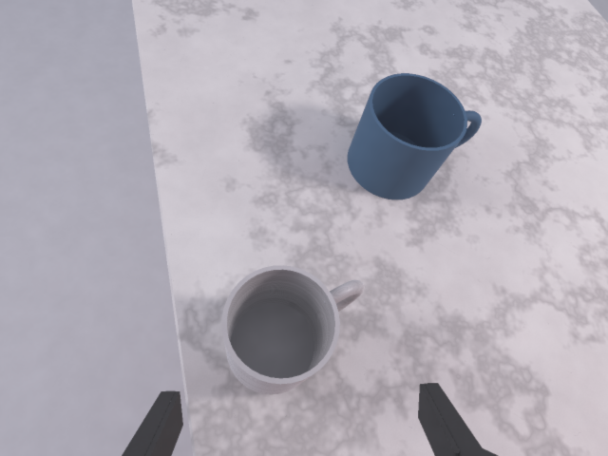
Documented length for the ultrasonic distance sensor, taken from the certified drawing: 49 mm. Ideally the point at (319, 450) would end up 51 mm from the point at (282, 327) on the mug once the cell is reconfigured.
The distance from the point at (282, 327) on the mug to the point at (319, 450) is 93 mm.
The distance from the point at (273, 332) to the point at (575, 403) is 262 mm.
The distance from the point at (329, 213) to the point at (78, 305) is 924 mm.
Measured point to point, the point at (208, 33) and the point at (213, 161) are 190 mm apart.
